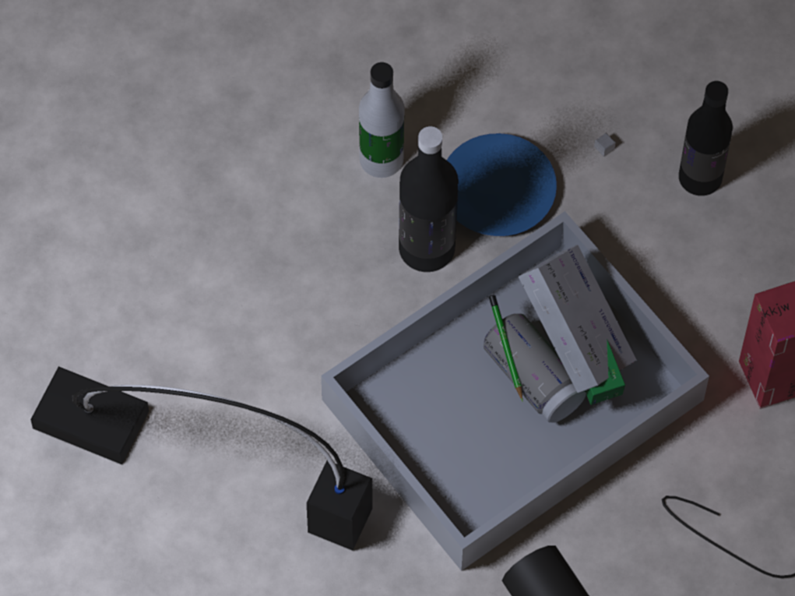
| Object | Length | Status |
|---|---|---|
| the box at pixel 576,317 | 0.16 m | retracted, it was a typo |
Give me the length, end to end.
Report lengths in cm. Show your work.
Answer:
Distance ≈ 411.3 cm
Opposite edges: (547, 260), (607, 378)
Size in the image = √((607 − 547)² + (378 − 260)²) = 132 px
Focal length ≈ 3210 px
Real size = distance × size in the image ÷ focal length = 411.3 × 132 ÷ 3210 = 16.9 cm
